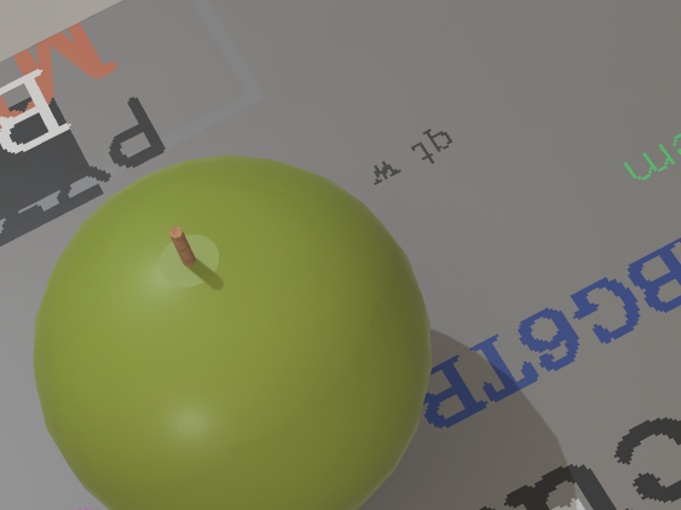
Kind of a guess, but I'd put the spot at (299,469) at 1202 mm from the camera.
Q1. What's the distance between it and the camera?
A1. Approximately 367 mm

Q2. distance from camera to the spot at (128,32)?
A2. Approximately 494 mm

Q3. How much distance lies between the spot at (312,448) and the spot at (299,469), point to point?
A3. Approximately 5 mm

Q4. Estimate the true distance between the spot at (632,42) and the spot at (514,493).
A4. Approximately 117 mm

